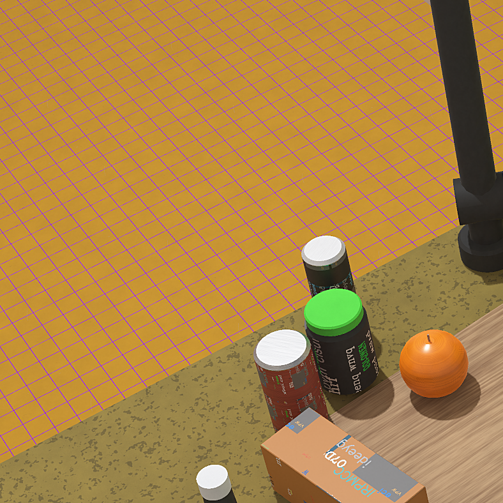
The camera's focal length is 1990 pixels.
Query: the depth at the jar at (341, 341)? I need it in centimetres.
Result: 229 cm
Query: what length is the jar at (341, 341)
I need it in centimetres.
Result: 13 cm
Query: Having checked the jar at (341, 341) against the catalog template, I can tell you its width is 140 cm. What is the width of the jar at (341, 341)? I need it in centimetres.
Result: That 140 cm doesn't fit this picture. I'd estimate 7 cm.
